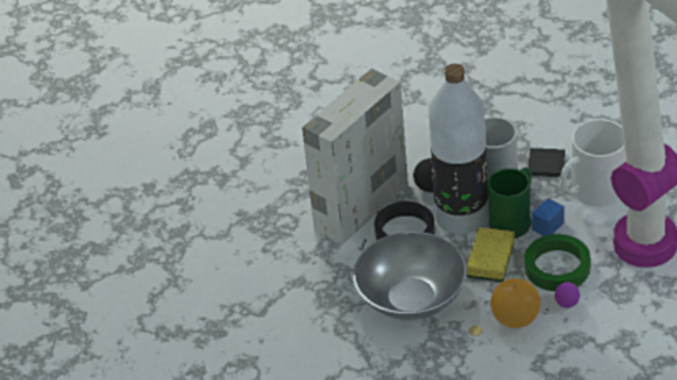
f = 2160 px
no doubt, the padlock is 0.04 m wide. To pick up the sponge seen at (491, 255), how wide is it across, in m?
0.06 m

